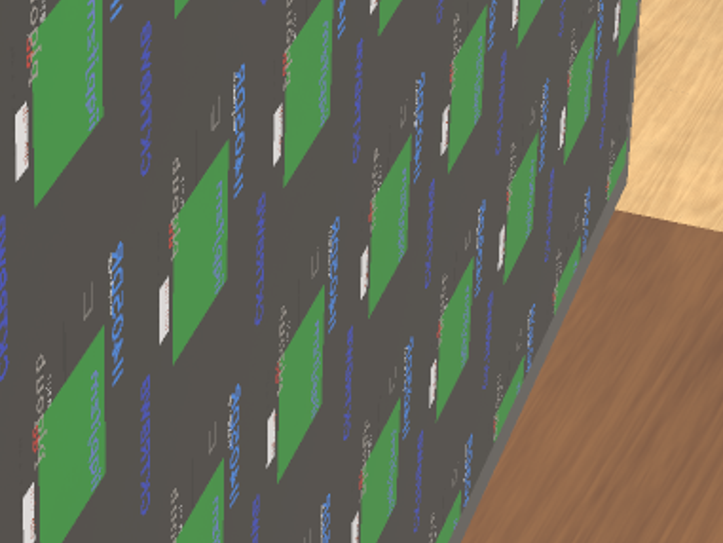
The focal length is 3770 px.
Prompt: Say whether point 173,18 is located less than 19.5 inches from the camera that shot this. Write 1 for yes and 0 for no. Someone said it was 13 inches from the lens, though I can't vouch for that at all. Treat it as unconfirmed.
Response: 0

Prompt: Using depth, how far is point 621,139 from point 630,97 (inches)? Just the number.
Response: 0.6

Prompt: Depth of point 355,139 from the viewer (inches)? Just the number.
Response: 30.4

